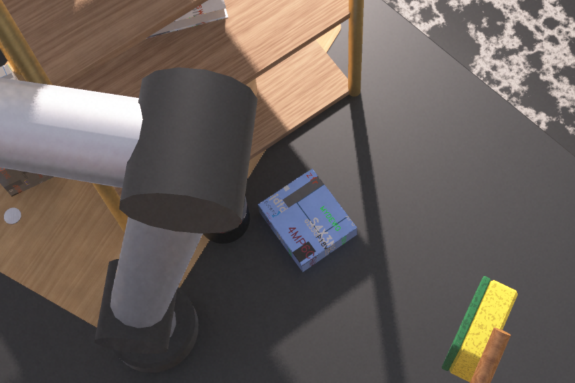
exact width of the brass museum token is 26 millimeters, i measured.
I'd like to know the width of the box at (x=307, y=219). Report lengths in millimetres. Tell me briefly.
The box at (x=307, y=219) has a width of 78 millimeters.
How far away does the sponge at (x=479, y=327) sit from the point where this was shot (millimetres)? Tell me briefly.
The z-distance from the camera to the sponge at (x=479, y=327) is 715 millimeters.
